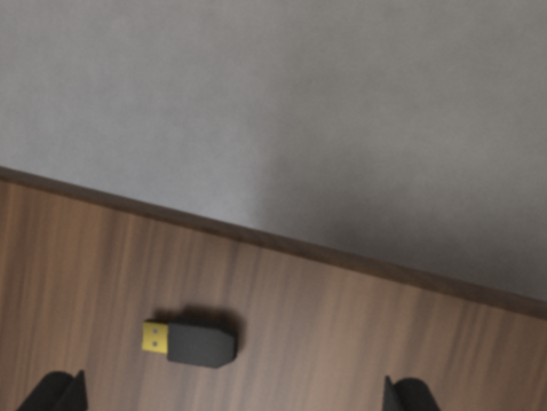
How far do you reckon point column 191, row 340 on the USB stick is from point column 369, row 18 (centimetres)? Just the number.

100.8

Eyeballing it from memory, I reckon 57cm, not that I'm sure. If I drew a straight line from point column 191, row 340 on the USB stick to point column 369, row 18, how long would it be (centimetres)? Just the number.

100.8

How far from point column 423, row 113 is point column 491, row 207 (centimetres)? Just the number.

24.6

